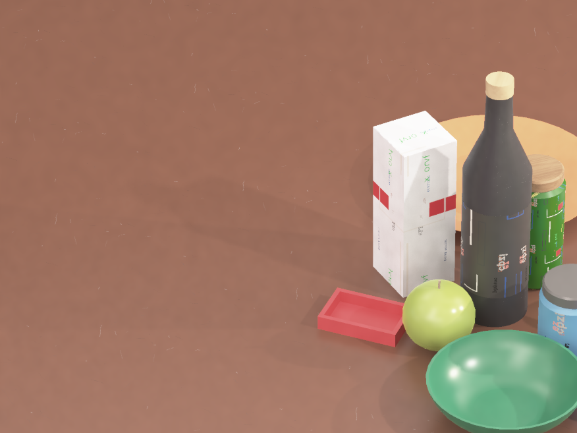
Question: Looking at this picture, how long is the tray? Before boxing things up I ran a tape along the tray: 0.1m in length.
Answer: 0.1m.

